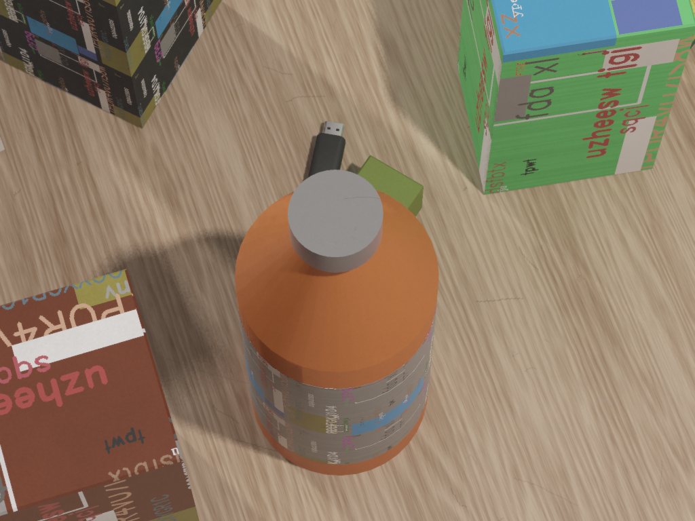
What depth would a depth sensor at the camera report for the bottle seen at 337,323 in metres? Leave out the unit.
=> 0.694
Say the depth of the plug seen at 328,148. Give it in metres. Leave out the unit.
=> 0.861
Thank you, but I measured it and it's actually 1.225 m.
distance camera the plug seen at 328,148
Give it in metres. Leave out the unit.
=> 1.225
